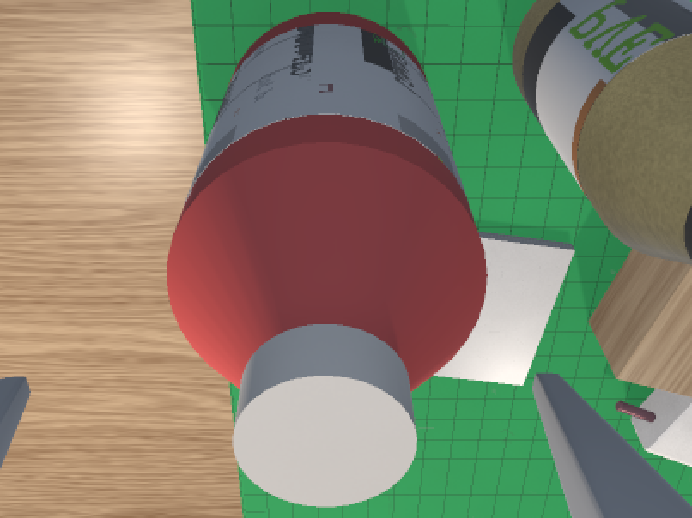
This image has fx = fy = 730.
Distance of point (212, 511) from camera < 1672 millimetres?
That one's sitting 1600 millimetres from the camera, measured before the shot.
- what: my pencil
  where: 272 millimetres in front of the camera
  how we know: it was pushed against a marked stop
Yes.
